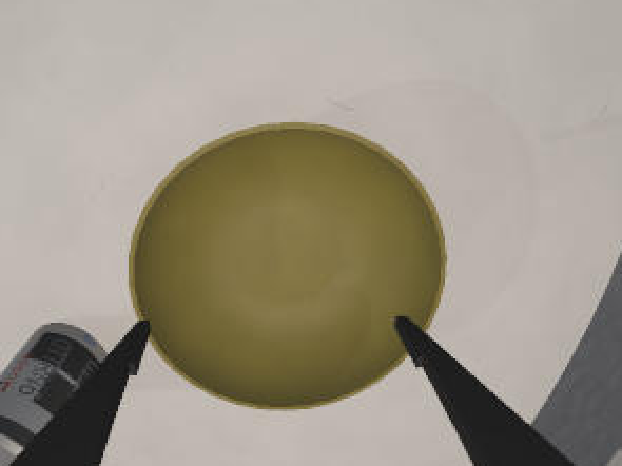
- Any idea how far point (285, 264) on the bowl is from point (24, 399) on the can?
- 0.175m
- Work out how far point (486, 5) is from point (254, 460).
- 0.378m
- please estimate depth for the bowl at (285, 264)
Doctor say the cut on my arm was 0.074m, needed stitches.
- 0.274m
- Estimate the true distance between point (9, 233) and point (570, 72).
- 0.401m
